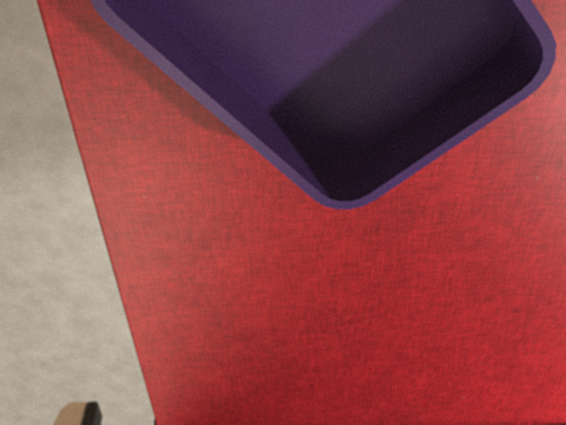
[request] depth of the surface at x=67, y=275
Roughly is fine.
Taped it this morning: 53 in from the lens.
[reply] 53 in.
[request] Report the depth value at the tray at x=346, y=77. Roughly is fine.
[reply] 14 in.
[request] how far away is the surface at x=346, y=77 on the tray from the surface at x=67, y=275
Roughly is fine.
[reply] 45 in.
